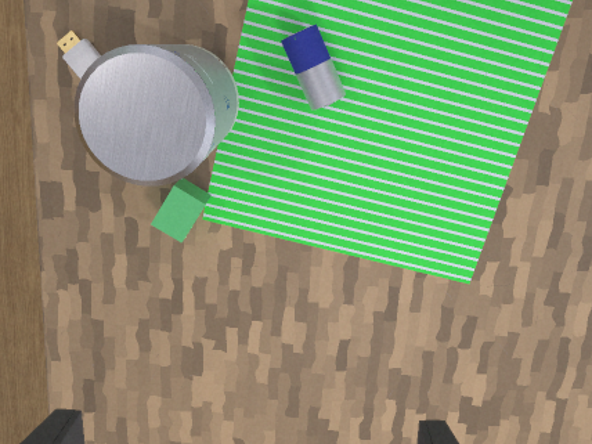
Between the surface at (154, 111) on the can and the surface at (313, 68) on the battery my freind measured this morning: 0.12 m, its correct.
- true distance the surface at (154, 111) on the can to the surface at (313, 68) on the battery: 0.12 m.
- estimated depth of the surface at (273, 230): 0.435 m.
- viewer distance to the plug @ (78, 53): 0.393 m.
